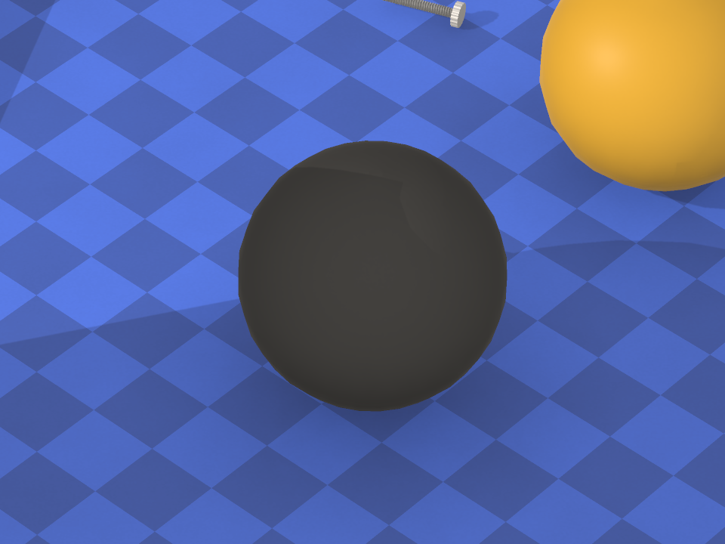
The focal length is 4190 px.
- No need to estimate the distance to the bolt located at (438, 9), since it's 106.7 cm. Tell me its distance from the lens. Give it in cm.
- 106.7 cm
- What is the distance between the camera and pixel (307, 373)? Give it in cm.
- around 93.7 cm
